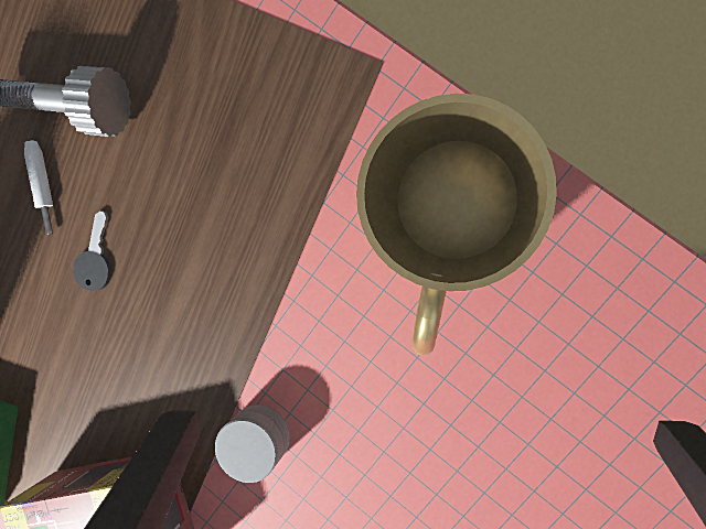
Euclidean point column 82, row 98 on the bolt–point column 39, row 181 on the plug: 7.6 cm
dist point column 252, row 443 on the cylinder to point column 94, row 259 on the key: 15.3 cm
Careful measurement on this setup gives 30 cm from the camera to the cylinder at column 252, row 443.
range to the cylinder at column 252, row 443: 30 cm
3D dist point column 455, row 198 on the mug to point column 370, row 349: 9.9 cm
